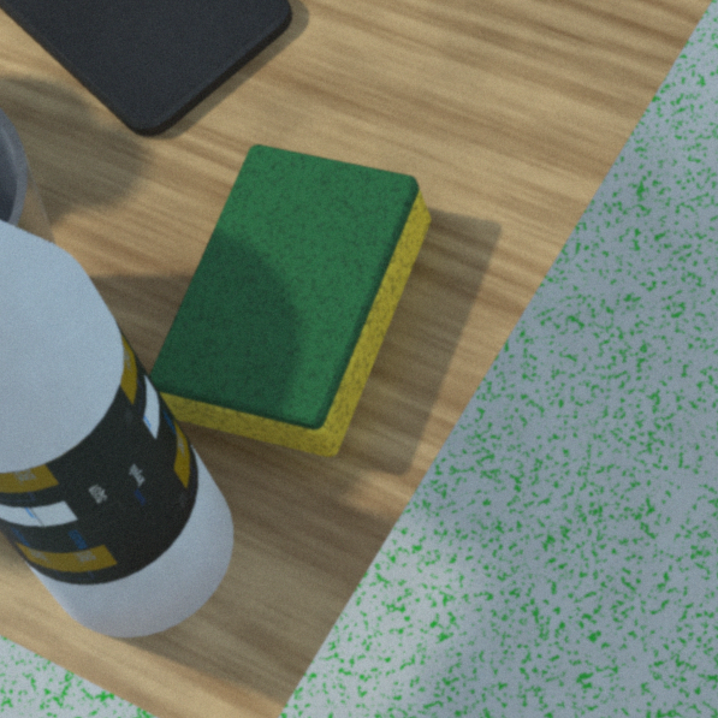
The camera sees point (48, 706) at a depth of 1.679 meters.
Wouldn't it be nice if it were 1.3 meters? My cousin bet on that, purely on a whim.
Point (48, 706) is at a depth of 1.679 meters.
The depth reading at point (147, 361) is 0.834 meters.
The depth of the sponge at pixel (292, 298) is 0.803 meters.
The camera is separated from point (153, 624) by 0.782 meters.
